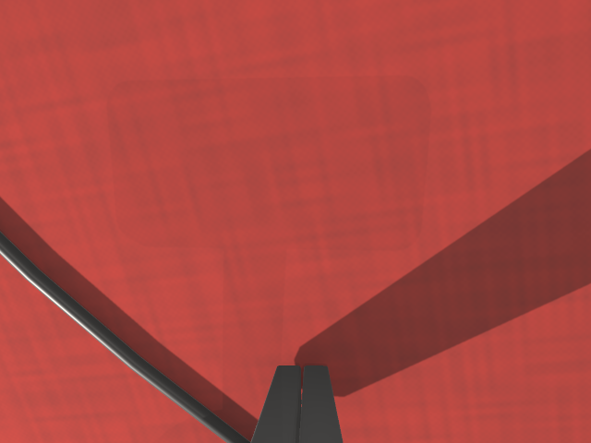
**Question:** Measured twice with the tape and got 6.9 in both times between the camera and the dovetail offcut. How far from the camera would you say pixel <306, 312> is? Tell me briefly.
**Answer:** Roughly 6.6 in.

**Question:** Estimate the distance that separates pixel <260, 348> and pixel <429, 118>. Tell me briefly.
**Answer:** 3.2 in or so.

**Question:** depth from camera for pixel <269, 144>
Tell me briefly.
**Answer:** Approximately 5.9 in.

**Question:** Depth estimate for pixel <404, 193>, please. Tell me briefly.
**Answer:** Somewhere near 5.9 in.

